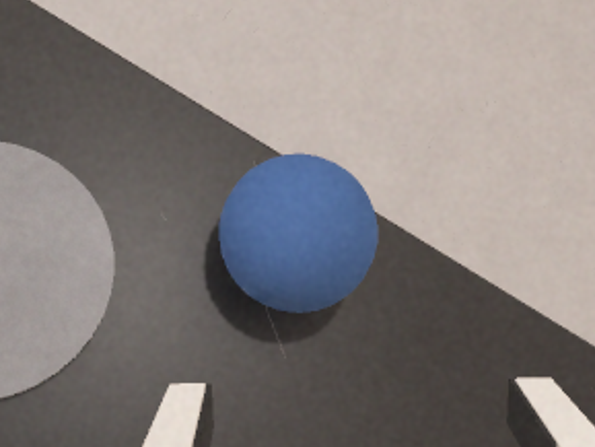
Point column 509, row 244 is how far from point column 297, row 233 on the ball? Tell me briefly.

Straight line: 103.5 cm.

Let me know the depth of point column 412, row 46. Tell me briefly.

128.1 cm from the camera.

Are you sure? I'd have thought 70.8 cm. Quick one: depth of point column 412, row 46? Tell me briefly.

About 128.1 cm.

